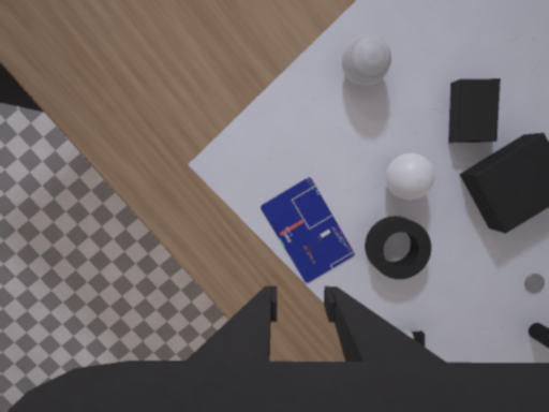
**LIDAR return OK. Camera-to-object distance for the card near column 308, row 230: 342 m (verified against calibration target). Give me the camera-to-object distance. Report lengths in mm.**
I think there's been a mix-up: it looks like 342 mm, not 342 m.

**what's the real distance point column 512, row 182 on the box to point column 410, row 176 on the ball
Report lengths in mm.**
Around 96 mm

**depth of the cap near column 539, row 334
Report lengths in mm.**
Around 351 mm

